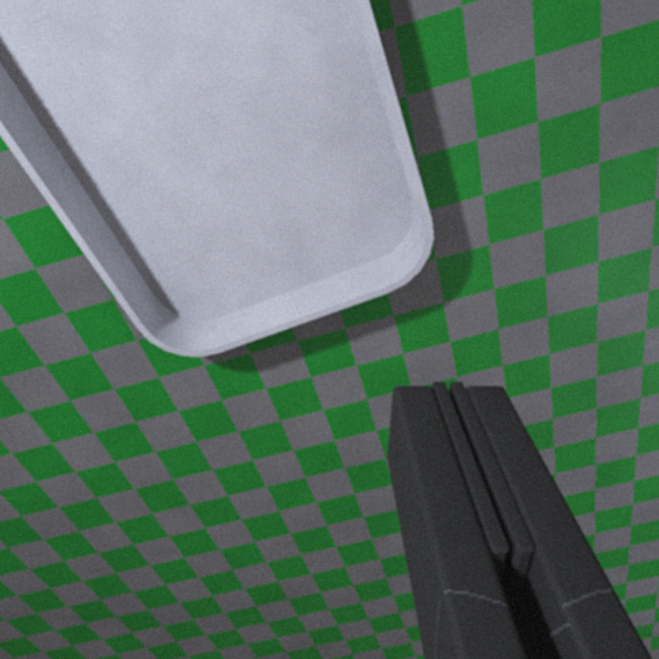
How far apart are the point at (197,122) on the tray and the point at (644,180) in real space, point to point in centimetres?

25.5

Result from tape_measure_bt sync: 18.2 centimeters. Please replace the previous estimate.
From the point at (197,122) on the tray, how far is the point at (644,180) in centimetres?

18.2

